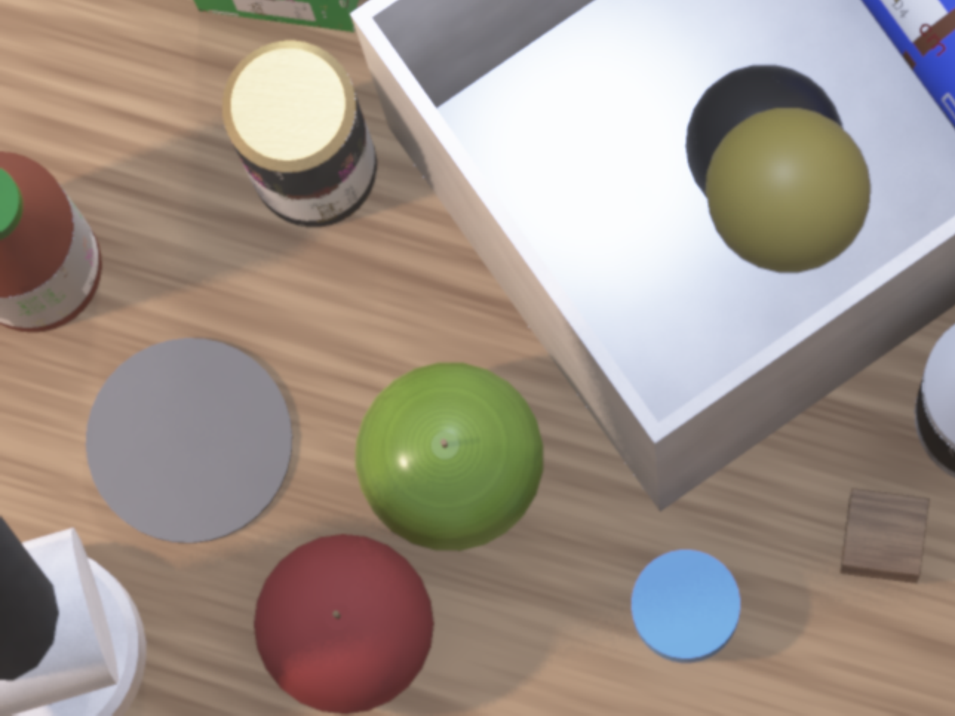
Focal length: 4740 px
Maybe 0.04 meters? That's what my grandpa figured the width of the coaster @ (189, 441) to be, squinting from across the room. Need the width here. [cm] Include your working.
Depth ≈ 198.2 cm
Edges: (86, 441), (291, 441)
Size in the image = 291 - 86 = 205 px
Physical size = depth * size in the image / focal length = 198.2 * 205 / 4740 = 8.6 cm
